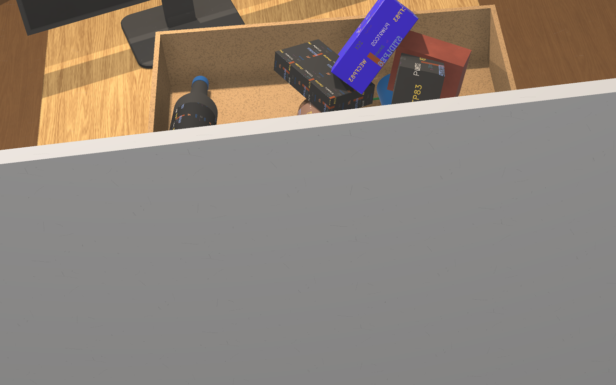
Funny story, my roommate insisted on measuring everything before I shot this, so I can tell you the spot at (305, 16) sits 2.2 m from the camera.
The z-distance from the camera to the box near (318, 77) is 1.86 m.
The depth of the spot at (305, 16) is 2.2 m.
